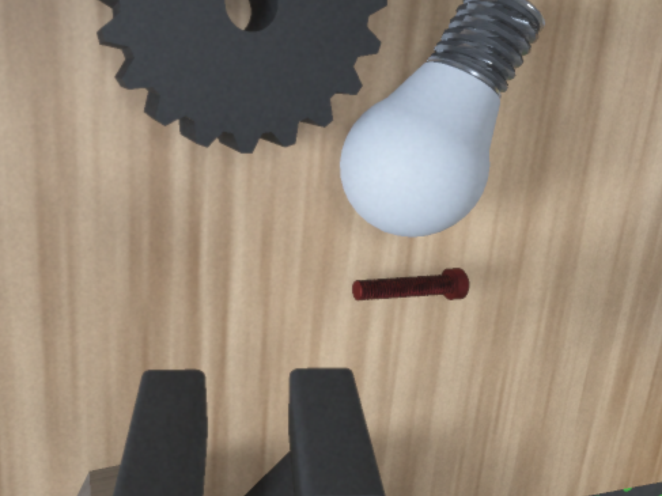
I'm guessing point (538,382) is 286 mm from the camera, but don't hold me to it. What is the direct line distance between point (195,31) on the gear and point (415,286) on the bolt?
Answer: 78 mm
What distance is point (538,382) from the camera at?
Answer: 179 mm
